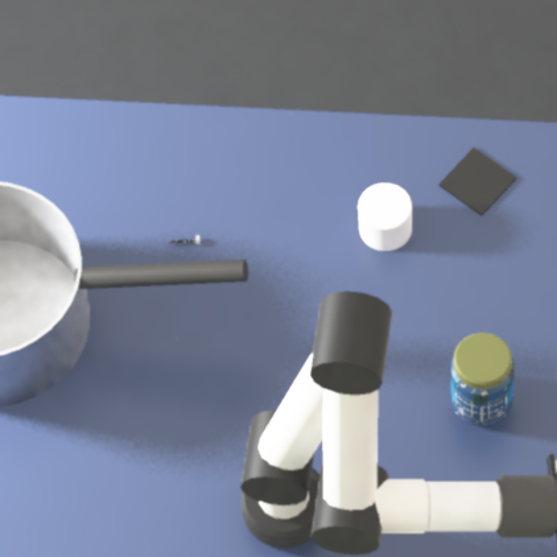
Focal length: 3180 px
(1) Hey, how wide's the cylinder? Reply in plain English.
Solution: It's about 0.05 meters across.
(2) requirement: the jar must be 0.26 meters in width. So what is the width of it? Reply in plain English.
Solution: roughly 0.06 meters
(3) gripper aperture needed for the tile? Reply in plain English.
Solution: Just about 0.06 meters.
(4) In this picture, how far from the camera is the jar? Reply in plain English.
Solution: That's 3.11 meters.
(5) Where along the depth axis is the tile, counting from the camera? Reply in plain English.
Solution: Estimated at 3.32 meters.
